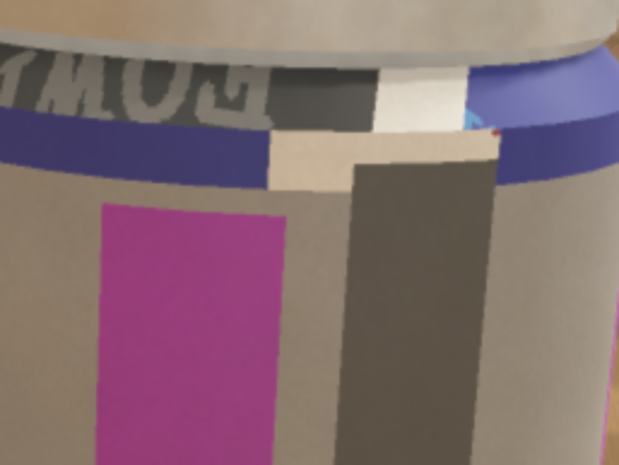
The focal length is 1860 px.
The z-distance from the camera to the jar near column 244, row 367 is 17.9 cm.
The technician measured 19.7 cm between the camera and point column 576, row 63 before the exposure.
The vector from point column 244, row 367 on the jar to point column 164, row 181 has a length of 2 cm.
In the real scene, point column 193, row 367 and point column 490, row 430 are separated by 3.2 cm, point to point.
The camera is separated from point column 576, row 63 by 19.7 cm.
